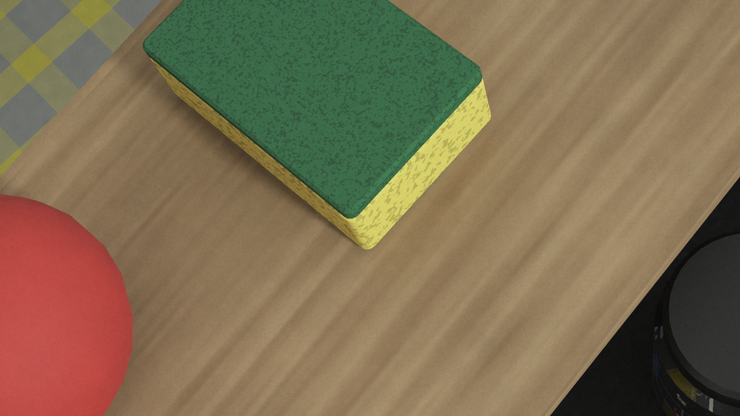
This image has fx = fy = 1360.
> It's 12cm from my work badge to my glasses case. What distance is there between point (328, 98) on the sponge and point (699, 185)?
about 12cm
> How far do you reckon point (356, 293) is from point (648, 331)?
about 18cm
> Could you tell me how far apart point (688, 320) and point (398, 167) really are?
about 12.5cm
